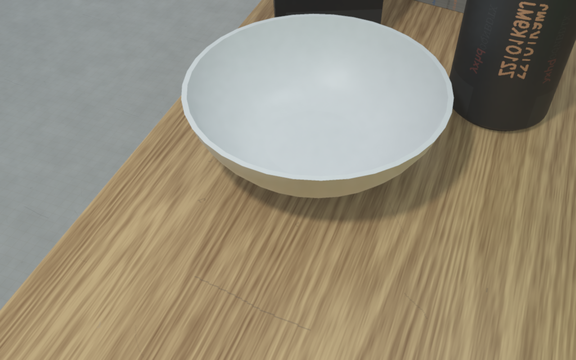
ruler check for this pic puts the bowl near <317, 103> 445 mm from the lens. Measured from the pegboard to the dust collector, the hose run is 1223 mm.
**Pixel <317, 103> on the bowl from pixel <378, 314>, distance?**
180 mm

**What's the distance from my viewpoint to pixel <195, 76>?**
395 mm

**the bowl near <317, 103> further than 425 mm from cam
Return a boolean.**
true

